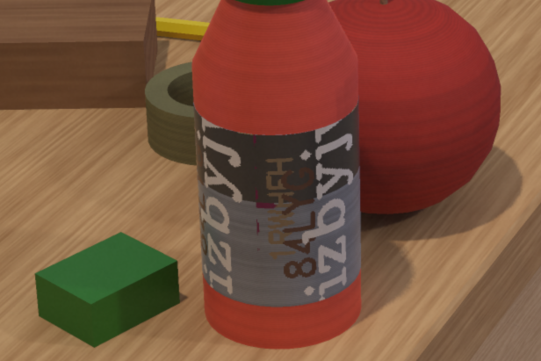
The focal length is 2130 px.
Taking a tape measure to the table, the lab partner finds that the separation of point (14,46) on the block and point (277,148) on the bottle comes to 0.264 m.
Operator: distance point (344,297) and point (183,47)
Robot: 0.29 m
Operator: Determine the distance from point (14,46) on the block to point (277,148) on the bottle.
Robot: 0.264 m
